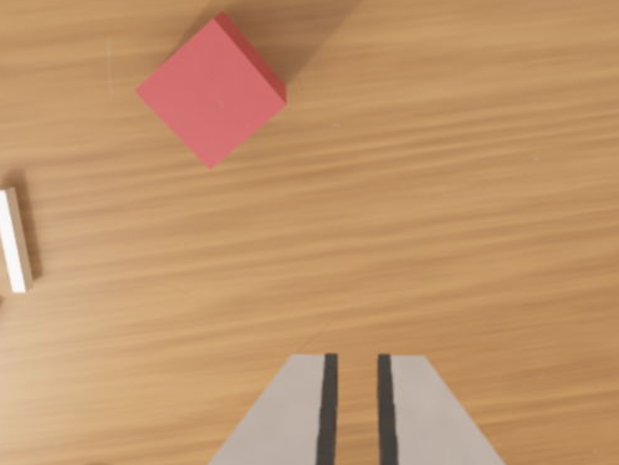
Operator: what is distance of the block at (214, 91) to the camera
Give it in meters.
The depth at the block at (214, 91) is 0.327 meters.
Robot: 0.327 meters.
